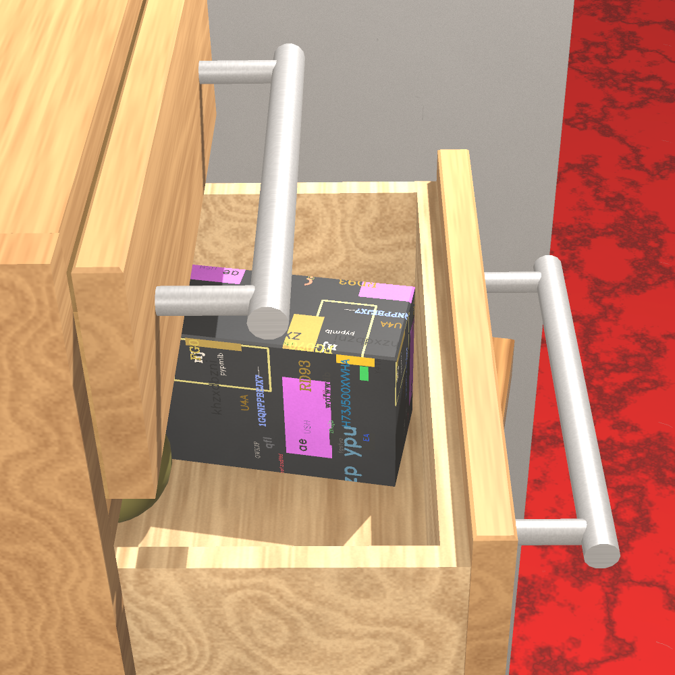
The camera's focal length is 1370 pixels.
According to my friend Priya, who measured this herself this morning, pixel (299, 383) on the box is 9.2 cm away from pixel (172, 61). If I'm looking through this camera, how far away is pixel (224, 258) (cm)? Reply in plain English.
The depth of pixel (224, 258) is 41.6 cm.
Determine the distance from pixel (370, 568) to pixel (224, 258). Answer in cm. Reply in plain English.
As the crow flies, pixel (370, 568) to pixel (224, 258) is 15.3 cm.
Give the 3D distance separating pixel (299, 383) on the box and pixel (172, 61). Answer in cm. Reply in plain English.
The segment joining pixel (299, 383) on the box and pixel (172, 61) has a length of 9.2 cm.
